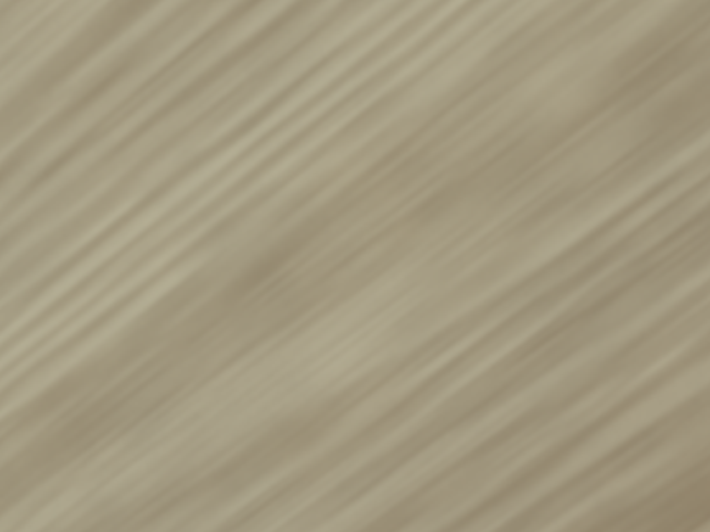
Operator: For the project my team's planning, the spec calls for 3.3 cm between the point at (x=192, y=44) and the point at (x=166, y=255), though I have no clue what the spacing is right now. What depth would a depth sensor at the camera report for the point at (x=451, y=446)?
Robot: 26.2 cm
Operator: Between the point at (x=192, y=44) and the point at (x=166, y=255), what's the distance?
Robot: 4.8 cm
